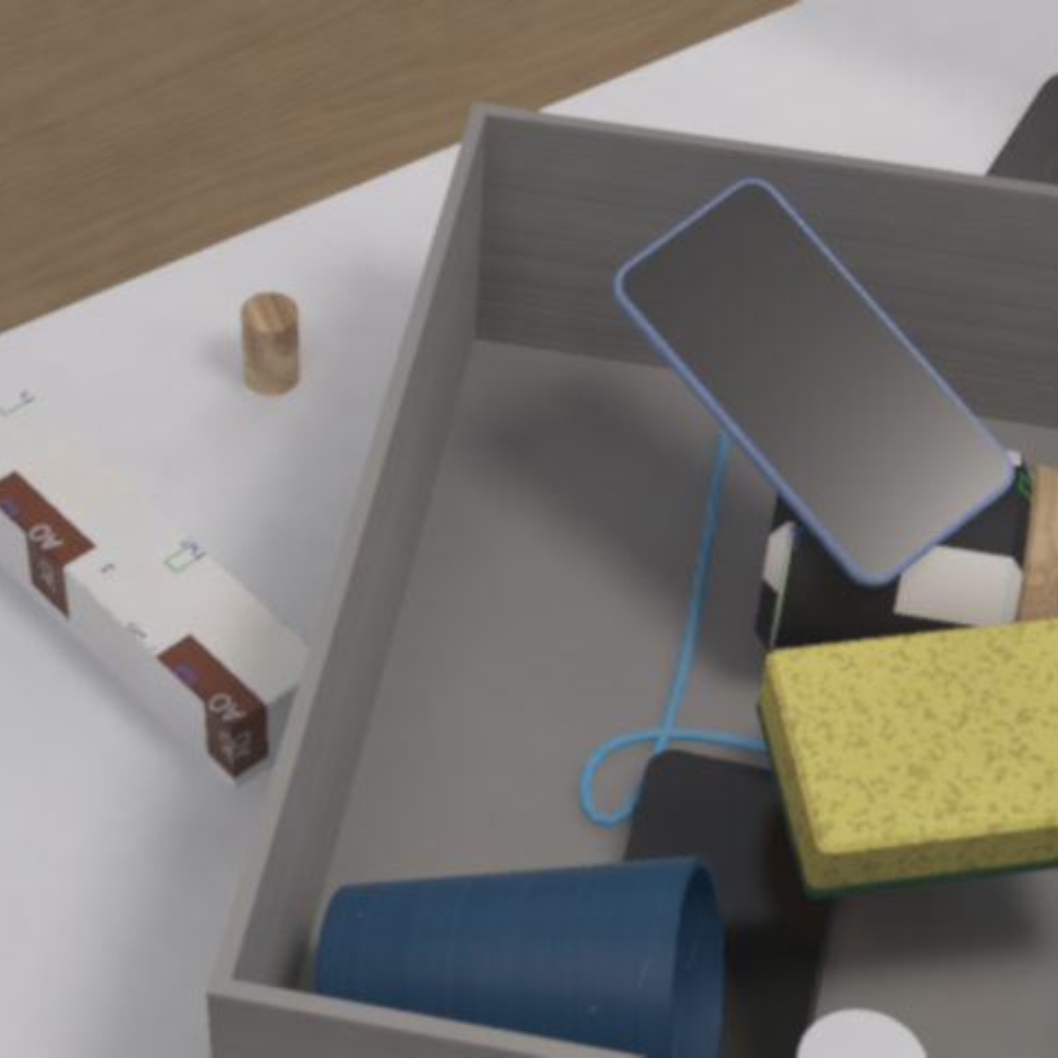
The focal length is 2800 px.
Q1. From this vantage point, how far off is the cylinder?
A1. roughly 1.093 m

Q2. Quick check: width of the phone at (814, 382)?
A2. roughly 0.07 m

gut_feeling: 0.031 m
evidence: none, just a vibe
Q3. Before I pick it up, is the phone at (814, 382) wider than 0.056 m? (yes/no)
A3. yes

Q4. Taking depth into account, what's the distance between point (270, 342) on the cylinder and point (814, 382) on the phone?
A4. roughly 0.231 m

